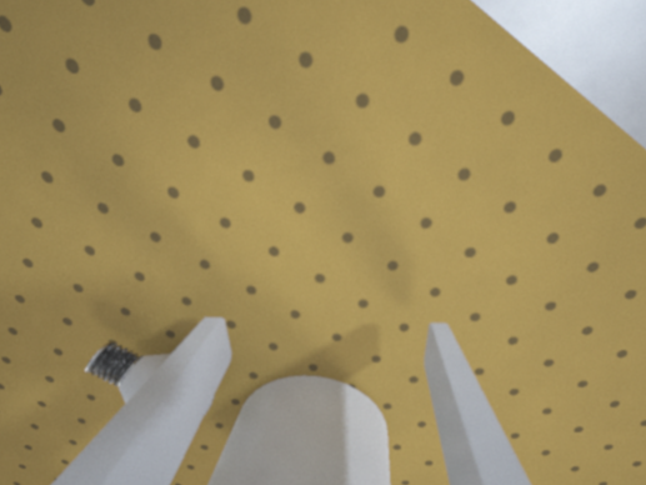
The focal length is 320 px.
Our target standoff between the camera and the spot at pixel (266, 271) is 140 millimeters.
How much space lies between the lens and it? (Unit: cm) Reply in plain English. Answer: The depth is 10.9 cm.
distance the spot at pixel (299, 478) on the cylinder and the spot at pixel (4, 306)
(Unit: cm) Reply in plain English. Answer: Straight line: 12.7 cm.
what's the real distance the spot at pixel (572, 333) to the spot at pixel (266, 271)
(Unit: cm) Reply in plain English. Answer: Estimated: 10.9 cm.
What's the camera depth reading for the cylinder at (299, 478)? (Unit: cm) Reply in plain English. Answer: Depth: 8.6 cm.
